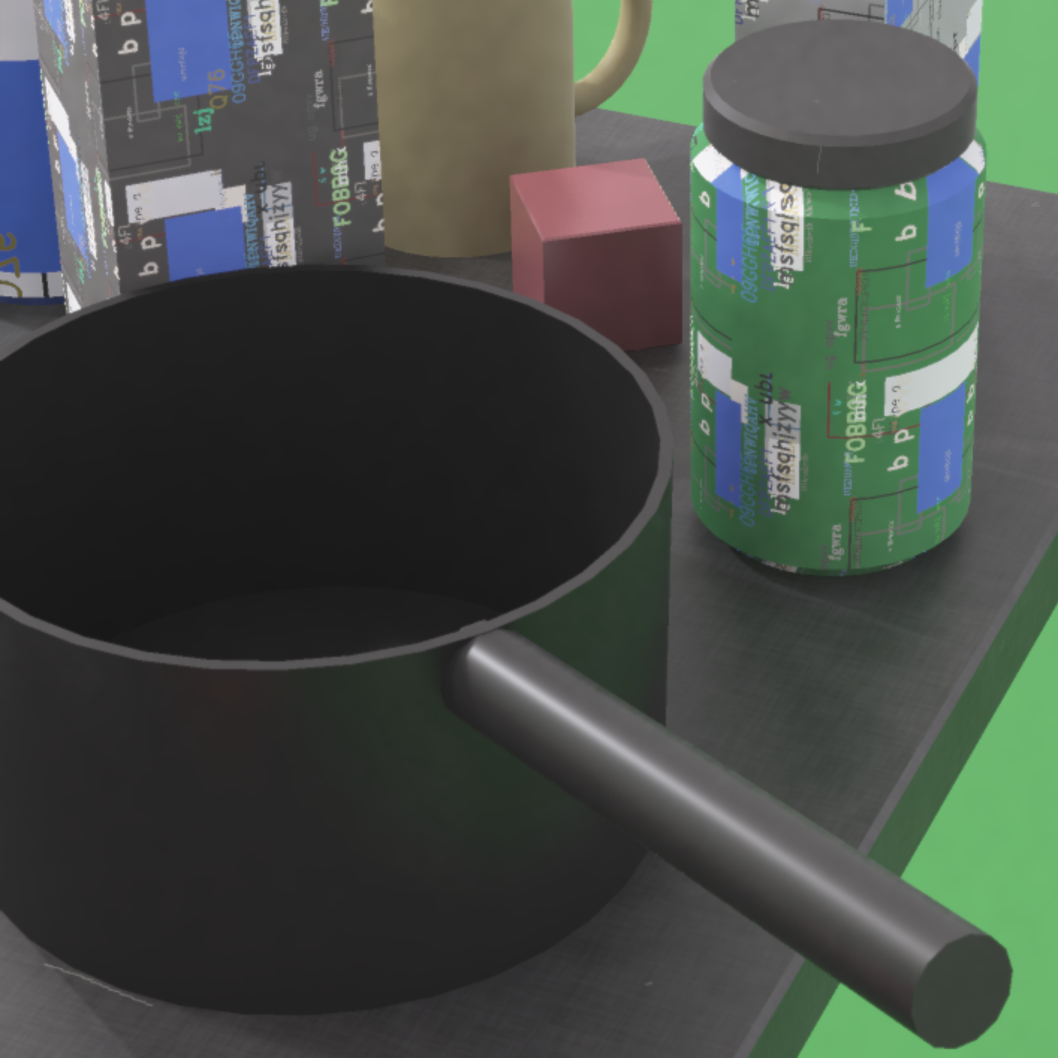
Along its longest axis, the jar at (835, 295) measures 141 millimeters.
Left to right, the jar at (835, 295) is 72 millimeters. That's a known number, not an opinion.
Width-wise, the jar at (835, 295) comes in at 72 millimeters.
